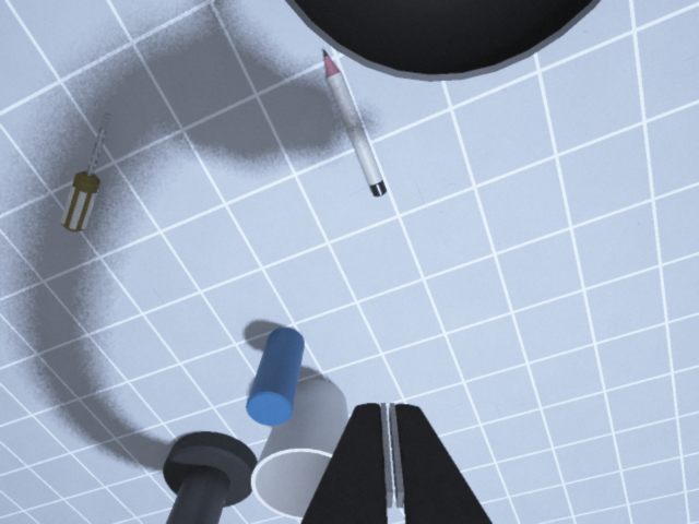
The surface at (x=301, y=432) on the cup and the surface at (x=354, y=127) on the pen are 8.7 inches apart.
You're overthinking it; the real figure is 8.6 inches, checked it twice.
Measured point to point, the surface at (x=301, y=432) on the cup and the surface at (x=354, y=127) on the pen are 8.6 inches apart.
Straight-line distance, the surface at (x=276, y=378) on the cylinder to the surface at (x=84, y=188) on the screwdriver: 7.2 inches.
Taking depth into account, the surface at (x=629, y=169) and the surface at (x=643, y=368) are 7.1 inches apart.
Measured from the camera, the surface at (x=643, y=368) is 14.1 inches away.
